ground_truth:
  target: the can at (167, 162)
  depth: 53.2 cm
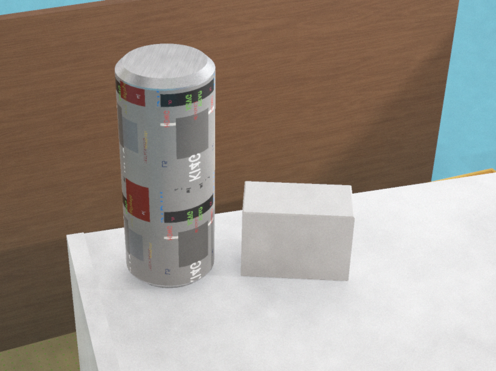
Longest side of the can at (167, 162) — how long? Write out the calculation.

Depth ≈ 53.2 cm (your figure)
Edges: (165, 43), (165, 287)
Apparent size = 287 - 43 = 244 px
Focal length ≈ 900 px
Physical size = depth * apparent size / focal length = 53.2 * 244 / 900 = 14.4 cm
